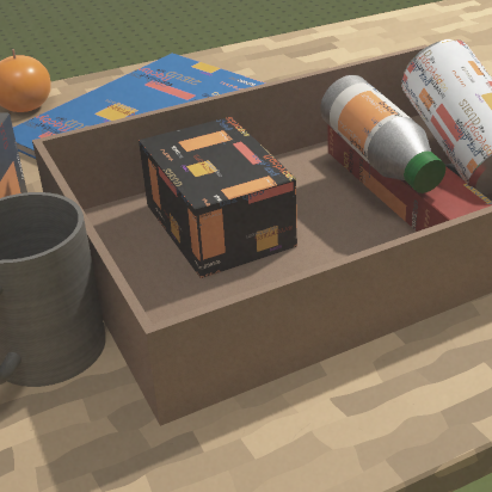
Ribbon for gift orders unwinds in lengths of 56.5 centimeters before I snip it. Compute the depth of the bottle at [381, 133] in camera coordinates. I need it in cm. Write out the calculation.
Actual size ≈ 4.8 cm
Endpoints: (363, 158), (404, 113)
Apparent size = √((404 − 363)² + (158 − 113)²) = 61 px
Focal length ≈ 840 px
Distance from the camera = focal length × actual size ÷ apparent size = 840 × 4.8 ÷ 61 = 66.1 cm
